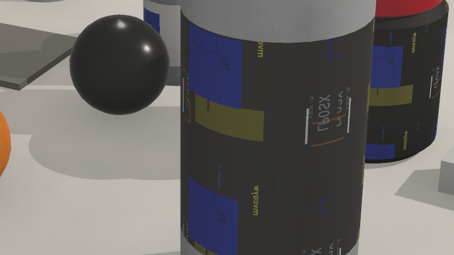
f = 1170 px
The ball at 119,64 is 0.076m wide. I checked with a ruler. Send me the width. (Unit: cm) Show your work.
True size ≈ 7.6 cm (from the question)
There's nothing to calculate: the width is 7.6 cm.
